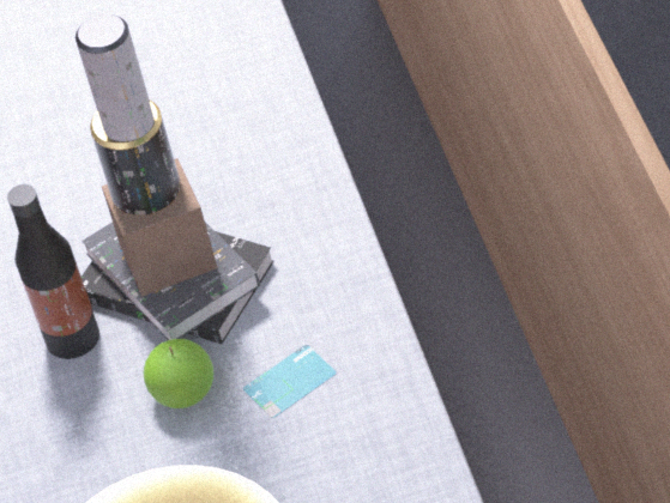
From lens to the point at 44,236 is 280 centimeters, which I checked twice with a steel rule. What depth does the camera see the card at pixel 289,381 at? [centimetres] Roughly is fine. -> 287 centimeters
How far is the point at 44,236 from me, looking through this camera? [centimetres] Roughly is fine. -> 280 centimeters
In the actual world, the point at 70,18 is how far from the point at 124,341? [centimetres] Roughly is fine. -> 58 centimeters
